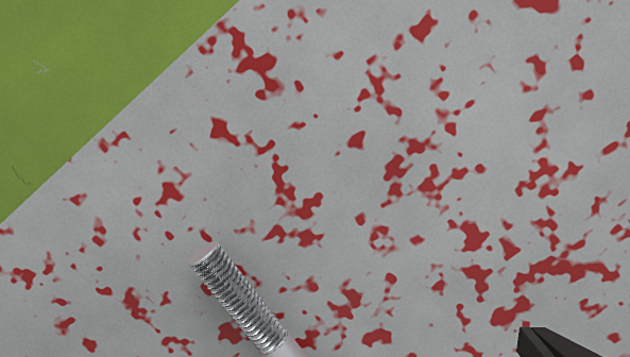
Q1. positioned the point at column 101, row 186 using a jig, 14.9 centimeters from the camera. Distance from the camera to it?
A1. According to the information above, 14.9 centimeters.

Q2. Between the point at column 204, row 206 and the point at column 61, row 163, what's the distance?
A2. I get 4.1 centimeters.

